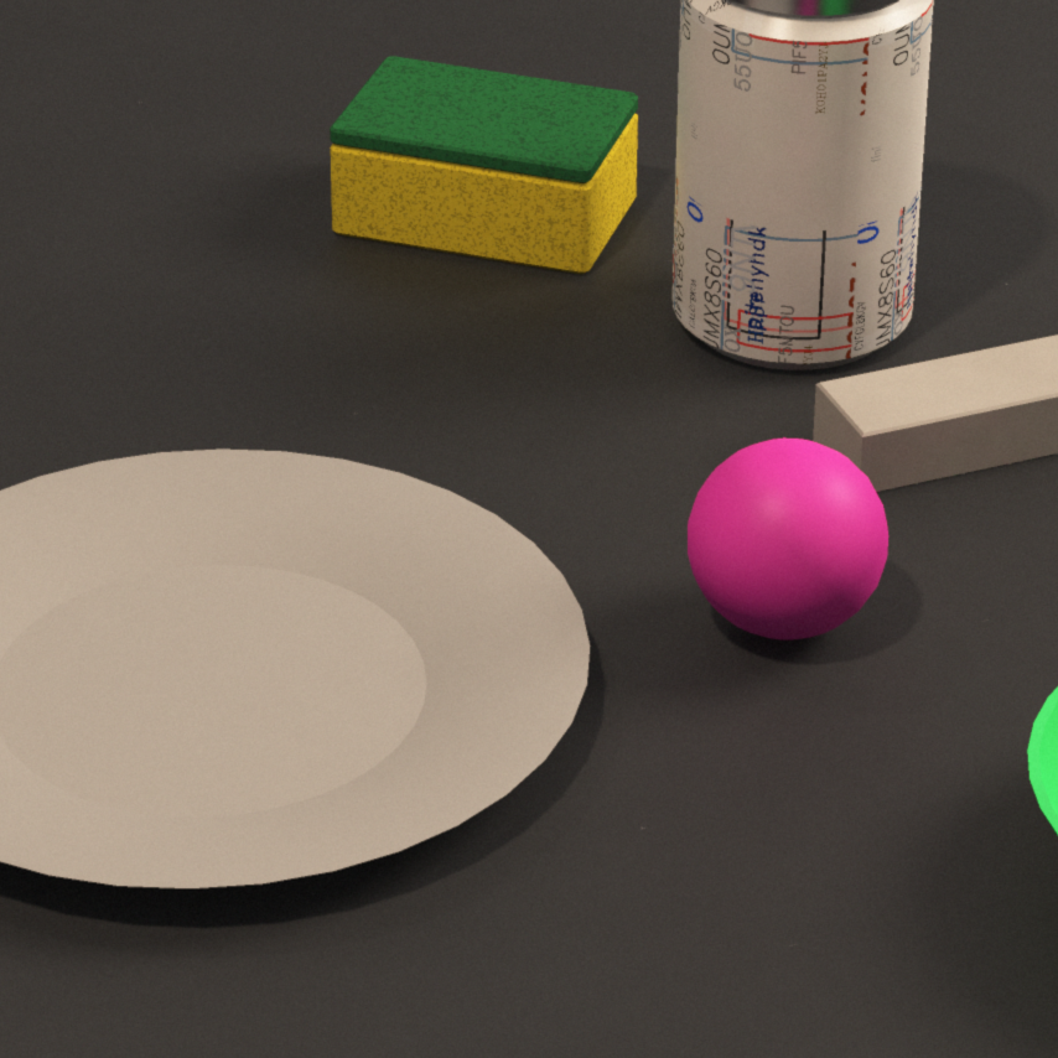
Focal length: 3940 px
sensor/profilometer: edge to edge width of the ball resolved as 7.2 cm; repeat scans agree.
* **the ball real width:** 7.2 cm
